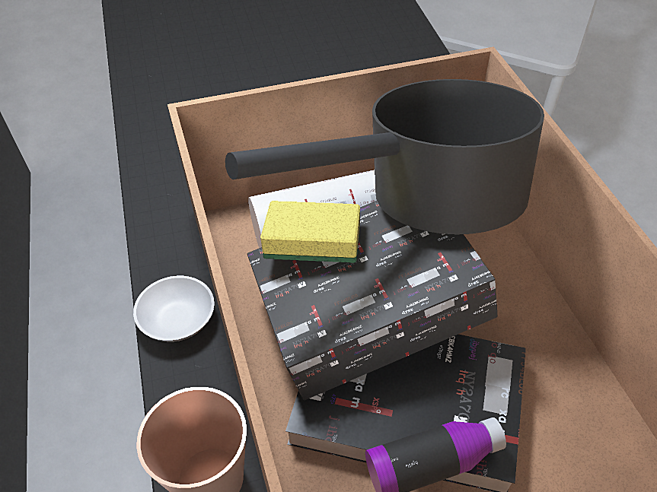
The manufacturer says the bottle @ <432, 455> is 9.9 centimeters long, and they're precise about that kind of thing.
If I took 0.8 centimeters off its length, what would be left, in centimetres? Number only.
9.1
